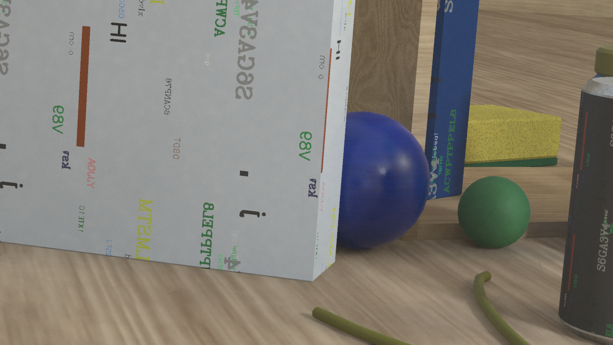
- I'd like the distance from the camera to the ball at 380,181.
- 760 mm
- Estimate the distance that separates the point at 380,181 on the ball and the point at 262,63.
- 98 mm
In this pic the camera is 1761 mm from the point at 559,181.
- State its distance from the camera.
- 1761 mm
